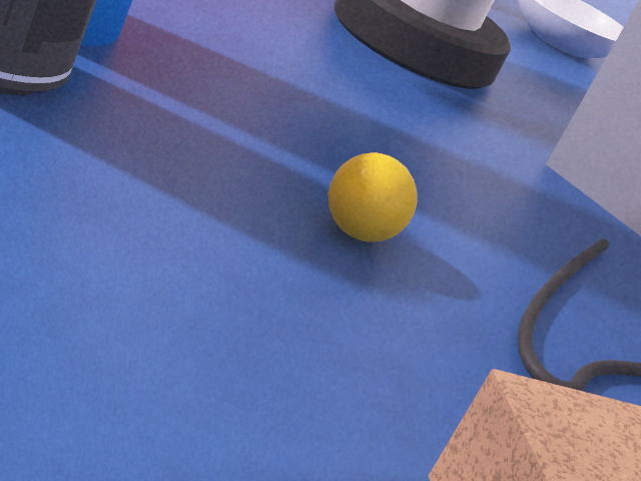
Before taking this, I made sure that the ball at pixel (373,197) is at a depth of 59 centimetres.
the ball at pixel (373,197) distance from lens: 59 centimetres
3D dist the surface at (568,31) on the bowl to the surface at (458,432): 74 centimetres
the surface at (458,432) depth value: 45 centimetres
